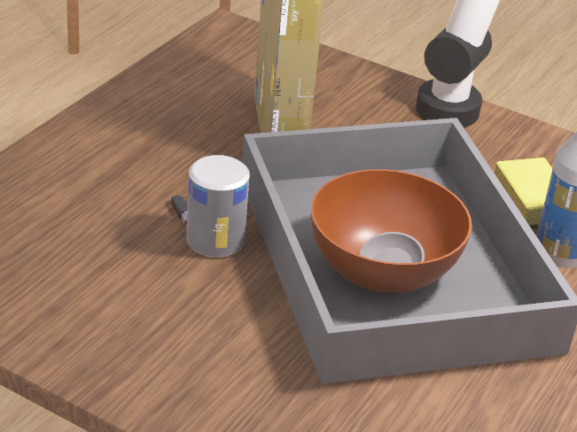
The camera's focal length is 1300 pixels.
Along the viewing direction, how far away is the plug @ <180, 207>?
Approximately 1.67 m
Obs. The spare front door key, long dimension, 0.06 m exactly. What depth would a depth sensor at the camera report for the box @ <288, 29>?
Approximately 1.64 m
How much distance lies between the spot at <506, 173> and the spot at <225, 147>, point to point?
Approximately 0.39 m
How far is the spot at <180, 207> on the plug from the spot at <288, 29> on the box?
Approximately 0.27 m
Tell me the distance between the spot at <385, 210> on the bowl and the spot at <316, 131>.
Approximately 0.15 m
